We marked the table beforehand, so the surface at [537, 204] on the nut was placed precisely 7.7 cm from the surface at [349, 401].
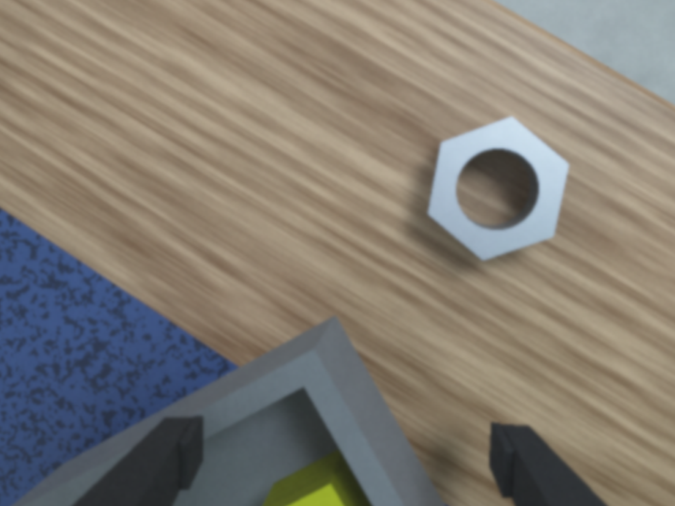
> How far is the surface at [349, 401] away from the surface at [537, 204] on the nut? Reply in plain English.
I'll go with the given 7.7 cm.
